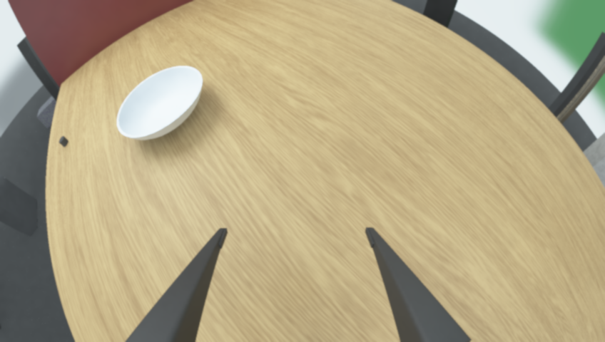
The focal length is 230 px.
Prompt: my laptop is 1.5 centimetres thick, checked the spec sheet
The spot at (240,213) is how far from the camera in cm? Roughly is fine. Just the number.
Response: 21

